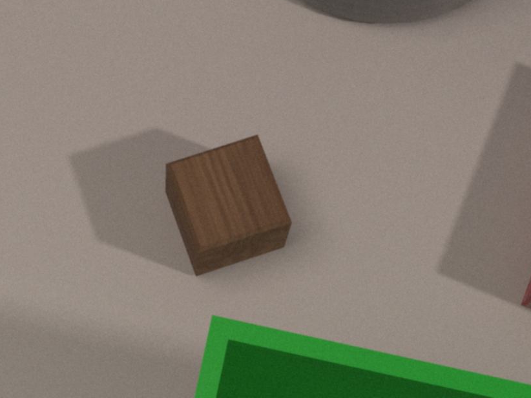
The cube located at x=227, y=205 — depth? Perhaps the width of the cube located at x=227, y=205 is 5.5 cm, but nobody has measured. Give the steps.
Actual size ≈ 3.6 cm
Opposite edges: (176, 221), (277, 187)
Apparent size = √((277 − 176)² + (221 − 187)²) = 107 px
Focal length ≈ 1400 px
Distance = focal length × actual size ÷ apparent size = 1400 × 3.6 ÷ 107 = 47.1 cm
